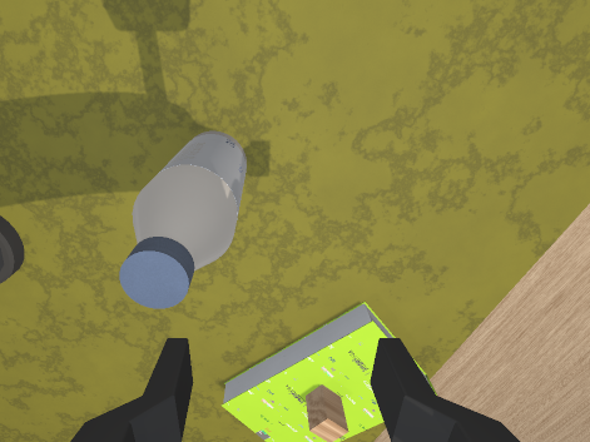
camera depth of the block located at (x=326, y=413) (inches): 14.4
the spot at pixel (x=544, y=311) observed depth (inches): 57.3
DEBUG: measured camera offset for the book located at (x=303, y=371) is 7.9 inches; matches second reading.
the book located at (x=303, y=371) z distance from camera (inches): 7.9
